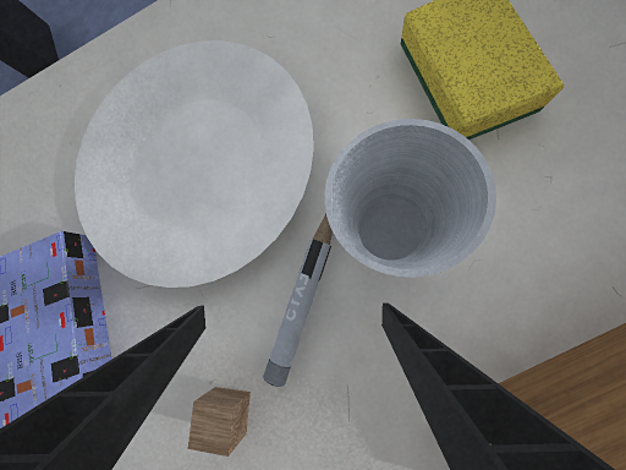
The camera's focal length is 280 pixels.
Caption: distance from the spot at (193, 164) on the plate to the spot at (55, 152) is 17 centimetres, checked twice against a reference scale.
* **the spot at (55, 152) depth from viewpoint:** 30 centimetres
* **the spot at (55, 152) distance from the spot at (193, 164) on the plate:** 17 centimetres
